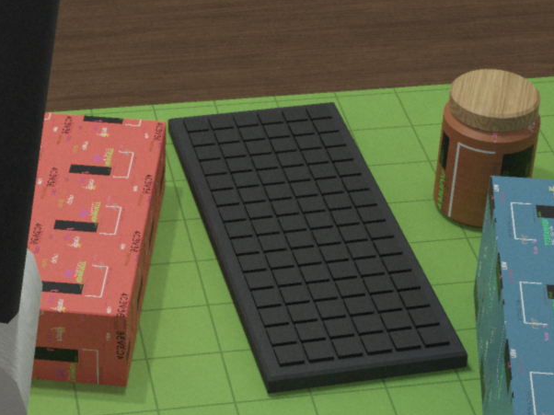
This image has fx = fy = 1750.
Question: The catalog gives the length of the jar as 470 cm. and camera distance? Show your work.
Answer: 470 cm can't be right, so I'll go by the picture.
Physical size: about 11.0 cm
Opposite edges: (473, 226), (499, 70)
Size in pixels = sqrt((499 - 473)^2 + (226 - 70)^2) = 158 px
Distance = focal length * physical size / size in pixels = 1750 * 11.0 / 158 = 121.8 cm
